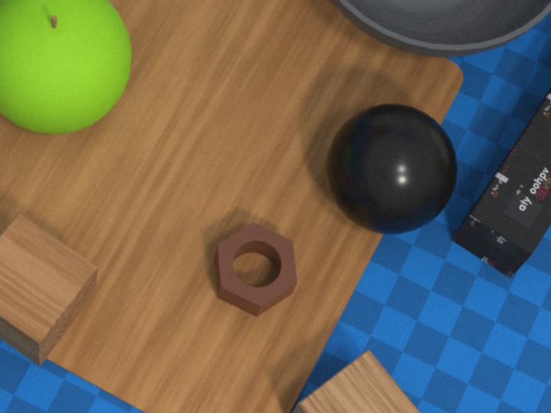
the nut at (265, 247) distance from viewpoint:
34 in.
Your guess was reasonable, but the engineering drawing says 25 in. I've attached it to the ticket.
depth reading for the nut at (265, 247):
25 in.
